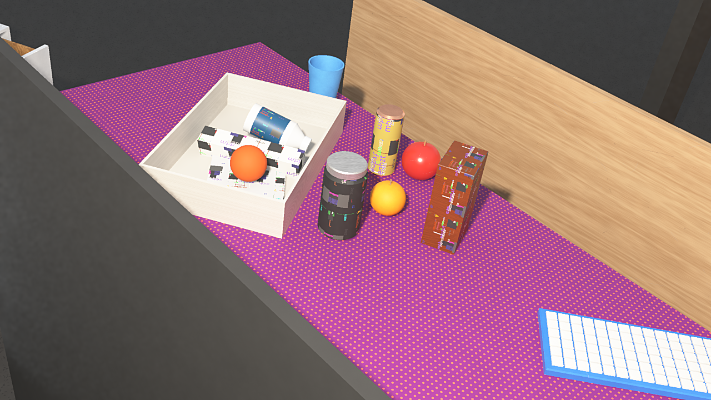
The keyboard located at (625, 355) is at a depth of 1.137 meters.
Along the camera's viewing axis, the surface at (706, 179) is 1.485 meters out.
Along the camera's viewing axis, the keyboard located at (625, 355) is 1.137 meters out.
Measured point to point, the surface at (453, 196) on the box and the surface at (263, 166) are 0.348 meters apart.
